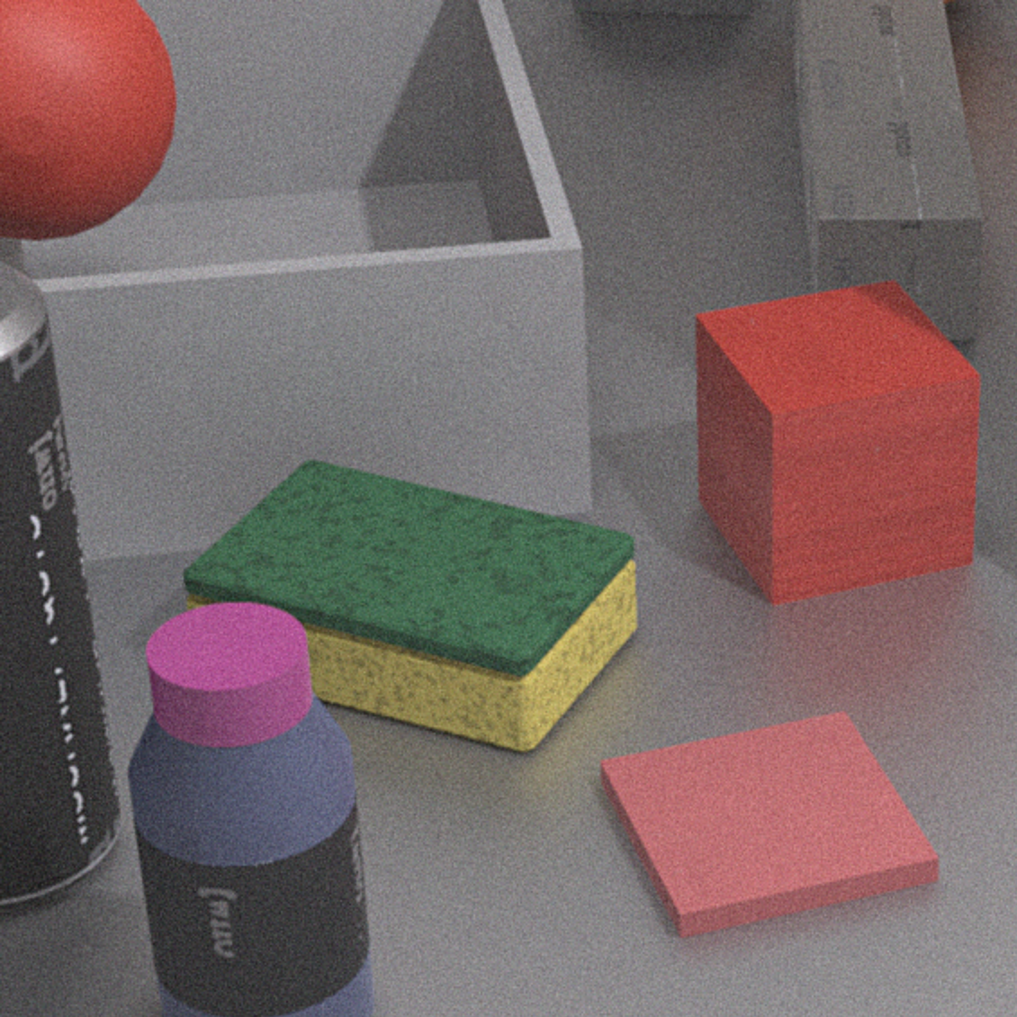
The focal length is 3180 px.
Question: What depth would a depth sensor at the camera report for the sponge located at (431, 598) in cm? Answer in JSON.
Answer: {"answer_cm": 73.1}

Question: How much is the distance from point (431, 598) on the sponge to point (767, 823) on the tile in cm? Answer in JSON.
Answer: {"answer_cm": 9.9}

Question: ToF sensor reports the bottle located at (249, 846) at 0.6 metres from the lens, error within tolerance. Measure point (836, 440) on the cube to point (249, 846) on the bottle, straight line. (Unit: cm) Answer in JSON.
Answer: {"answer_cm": 21.1}

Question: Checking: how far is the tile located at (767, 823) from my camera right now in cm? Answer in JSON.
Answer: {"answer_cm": 69.4}

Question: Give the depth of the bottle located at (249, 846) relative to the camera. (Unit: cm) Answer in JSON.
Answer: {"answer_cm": 60}

